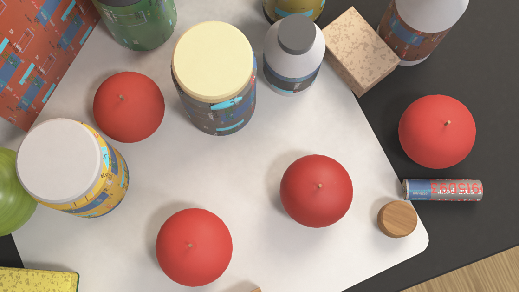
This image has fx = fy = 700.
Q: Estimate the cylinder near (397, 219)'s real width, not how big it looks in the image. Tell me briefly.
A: Roughly 3.3 centimetres.
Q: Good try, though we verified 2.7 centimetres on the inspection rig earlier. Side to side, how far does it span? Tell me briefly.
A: 2.7 centimetres wide.
